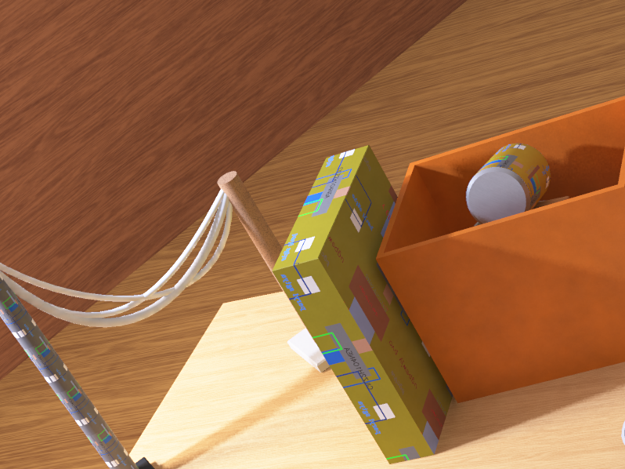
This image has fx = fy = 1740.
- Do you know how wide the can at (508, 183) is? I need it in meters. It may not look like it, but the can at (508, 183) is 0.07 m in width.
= 0.07
